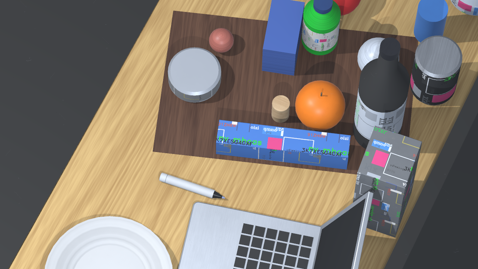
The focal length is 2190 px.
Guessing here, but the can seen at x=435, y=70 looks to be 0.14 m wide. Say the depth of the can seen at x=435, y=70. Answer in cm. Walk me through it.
True size ≈ 7.3 cm
Edges: (413, 65), (458, 75)
Apparent size = sqrt((458 - 413)^2 + (75 - 65)^2) = 46 px
Distance = focal length * true size / apparent size = 2190 * 7.3 / 46 = 347.5 cm
